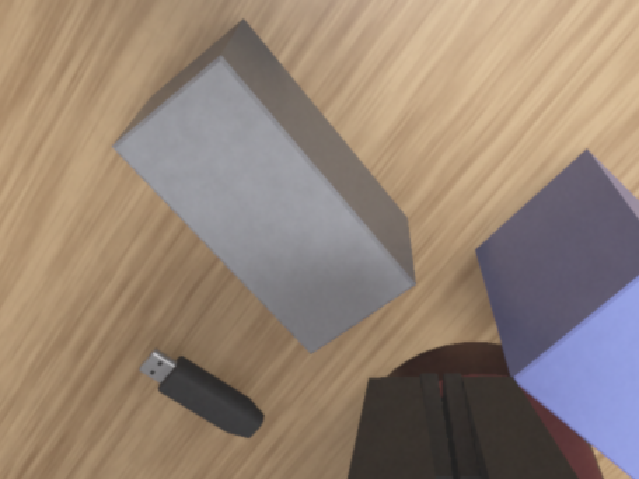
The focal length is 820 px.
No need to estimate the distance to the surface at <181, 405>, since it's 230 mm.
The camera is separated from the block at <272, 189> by 162 mm.
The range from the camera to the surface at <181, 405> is 230 mm.
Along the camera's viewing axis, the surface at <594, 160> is 185 mm out.
